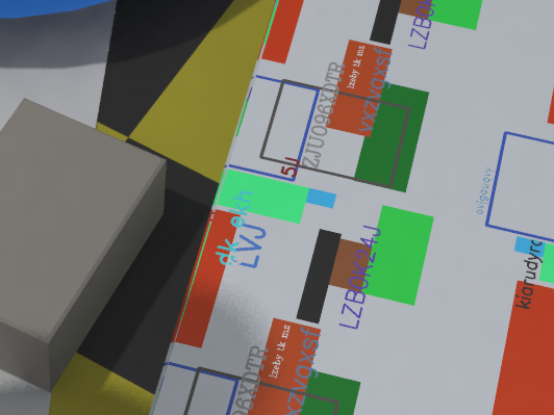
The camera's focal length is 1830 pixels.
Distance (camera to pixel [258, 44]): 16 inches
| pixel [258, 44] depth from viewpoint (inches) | 16 |
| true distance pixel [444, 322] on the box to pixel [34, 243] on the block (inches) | 3 |
